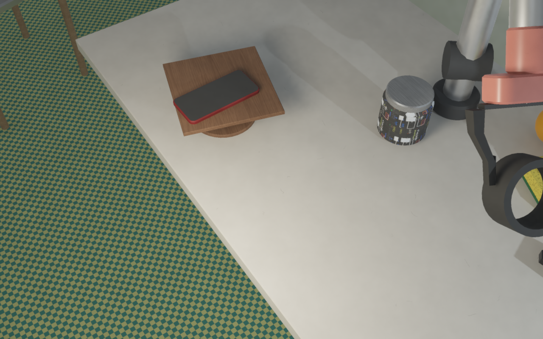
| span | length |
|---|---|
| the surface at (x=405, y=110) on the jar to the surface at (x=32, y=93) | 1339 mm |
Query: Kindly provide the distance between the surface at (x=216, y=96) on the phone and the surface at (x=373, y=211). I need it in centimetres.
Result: 25.1
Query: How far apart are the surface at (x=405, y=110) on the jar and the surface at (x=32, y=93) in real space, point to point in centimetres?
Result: 133.9
